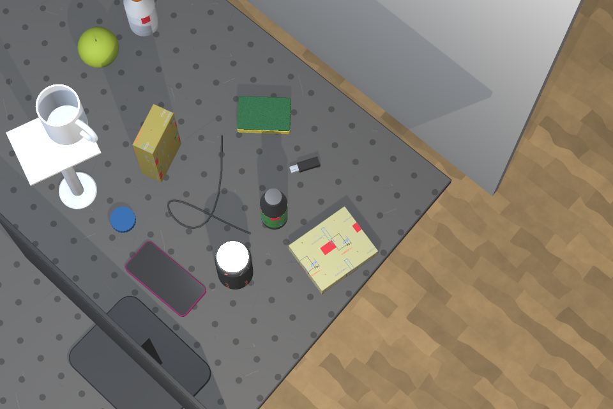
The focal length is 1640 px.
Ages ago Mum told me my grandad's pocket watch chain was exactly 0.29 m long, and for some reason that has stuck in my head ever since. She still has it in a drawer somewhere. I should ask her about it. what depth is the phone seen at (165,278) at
2.98 m
